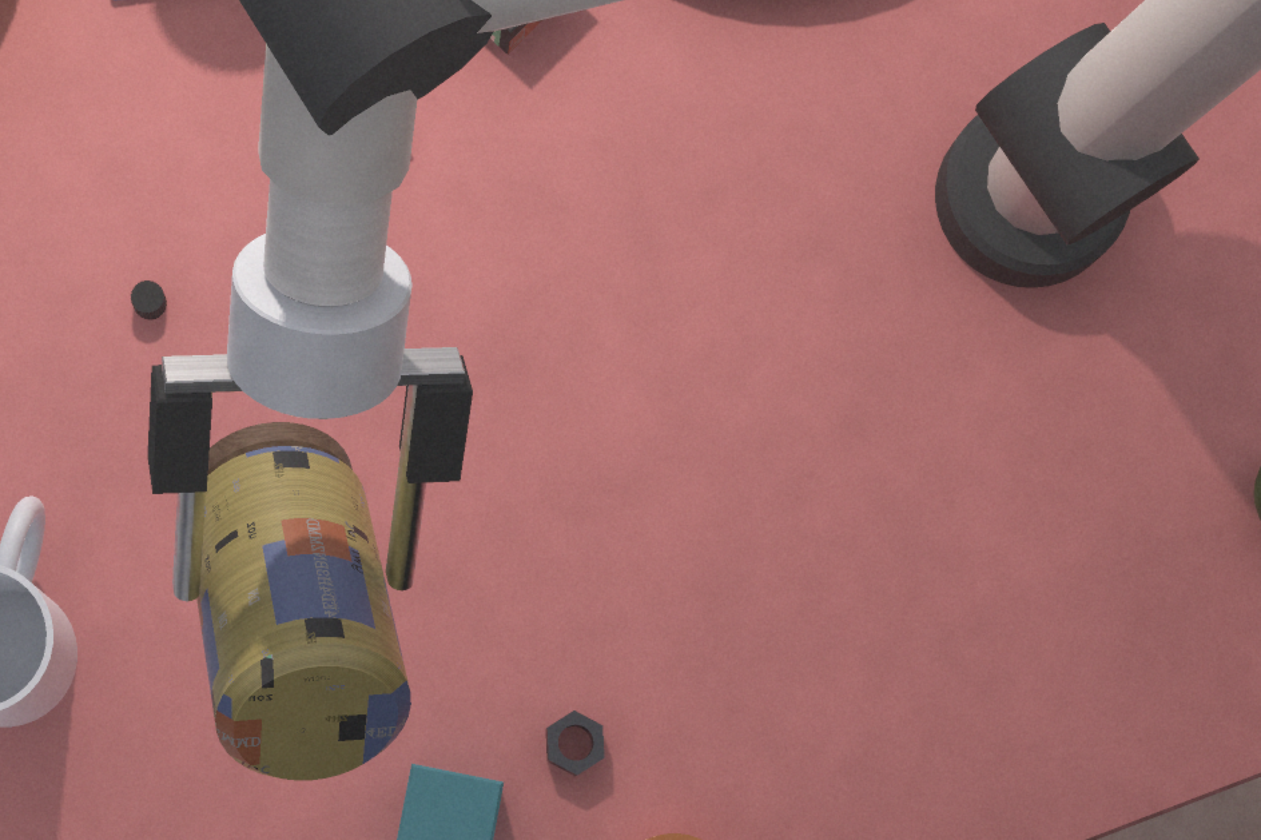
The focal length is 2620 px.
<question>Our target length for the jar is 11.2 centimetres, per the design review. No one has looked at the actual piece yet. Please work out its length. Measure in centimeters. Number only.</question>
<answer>14.7</answer>
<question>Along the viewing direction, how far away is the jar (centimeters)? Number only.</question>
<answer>96.9</answer>
